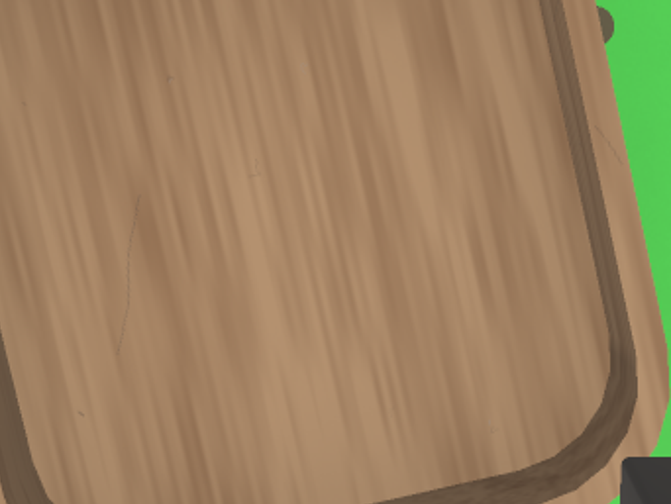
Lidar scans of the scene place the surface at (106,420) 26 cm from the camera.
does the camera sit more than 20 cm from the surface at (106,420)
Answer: yes
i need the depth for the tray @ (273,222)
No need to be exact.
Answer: approx. 25 cm
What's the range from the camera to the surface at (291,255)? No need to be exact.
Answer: approx. 26 cm
